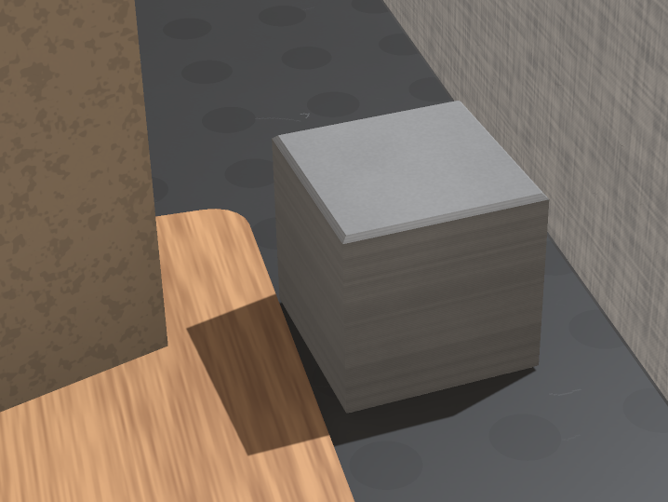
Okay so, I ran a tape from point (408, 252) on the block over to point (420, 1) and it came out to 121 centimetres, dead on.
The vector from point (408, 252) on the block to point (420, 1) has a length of 121 centimetres.
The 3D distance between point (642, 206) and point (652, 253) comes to 3 centimetres.
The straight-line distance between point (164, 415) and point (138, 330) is 3 centimetres.
